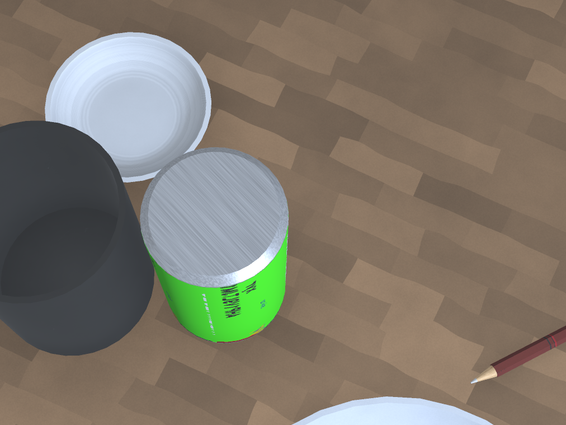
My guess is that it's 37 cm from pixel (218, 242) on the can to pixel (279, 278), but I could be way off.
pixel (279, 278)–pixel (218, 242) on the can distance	6 cm
